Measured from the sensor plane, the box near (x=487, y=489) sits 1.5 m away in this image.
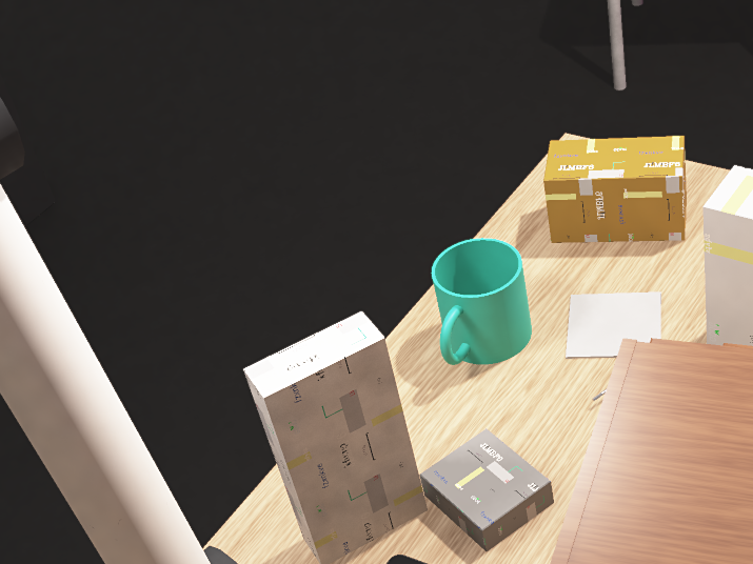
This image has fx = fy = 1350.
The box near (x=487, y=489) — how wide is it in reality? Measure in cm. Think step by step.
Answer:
Distance from the camera = 150.0 cm (given)
Edge pixels: (448, 516), (525, 460)
Span in pixels = sqrt((525 - 448)^2 + (516 - 460)^2) = 95 px
Actual span = distance from the camera * span in pixels / focal length = 150.0 * 95 / 1350 = 10.6 cm
